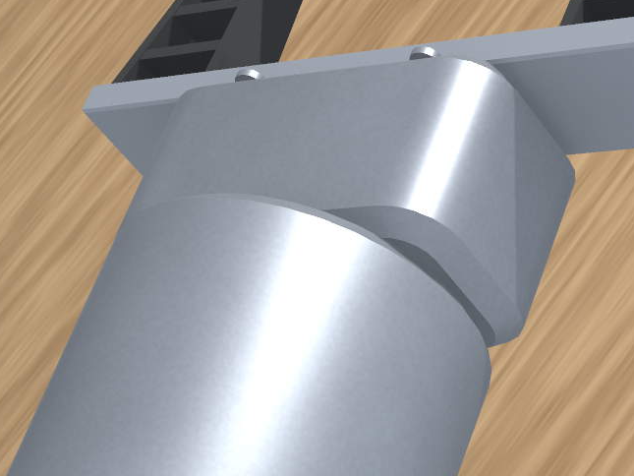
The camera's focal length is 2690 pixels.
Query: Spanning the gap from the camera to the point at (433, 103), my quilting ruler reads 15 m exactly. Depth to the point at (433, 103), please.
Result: That 15 m doesn't fit this picture. I'd estimate 15.3 inches.
